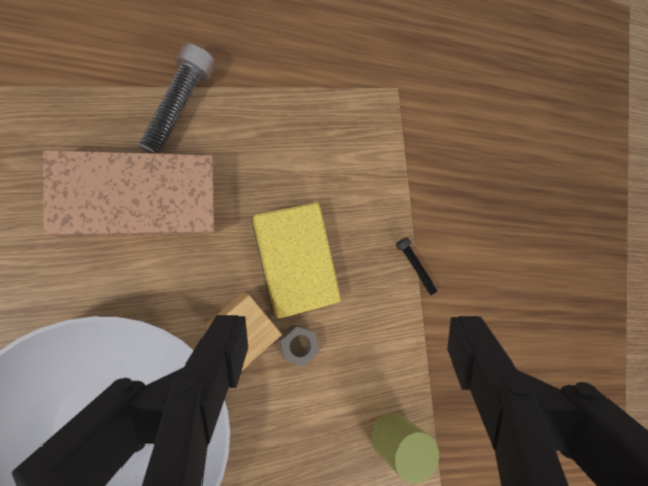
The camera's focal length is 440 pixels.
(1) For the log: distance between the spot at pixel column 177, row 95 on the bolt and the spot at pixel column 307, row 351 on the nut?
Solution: ~25.5 cm
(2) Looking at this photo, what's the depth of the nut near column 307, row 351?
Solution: ~40.9 cm
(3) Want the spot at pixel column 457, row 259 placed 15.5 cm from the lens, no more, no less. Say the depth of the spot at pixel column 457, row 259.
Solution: ~47.4 cm
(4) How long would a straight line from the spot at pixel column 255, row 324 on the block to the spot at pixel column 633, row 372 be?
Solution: ~141.6 cm
